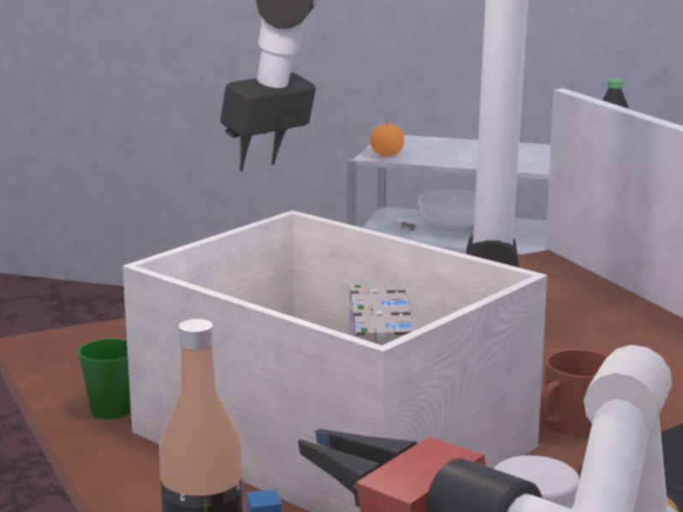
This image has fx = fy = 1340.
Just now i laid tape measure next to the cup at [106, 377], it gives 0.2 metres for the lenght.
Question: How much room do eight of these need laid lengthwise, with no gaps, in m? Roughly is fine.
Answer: 1.6 metres.

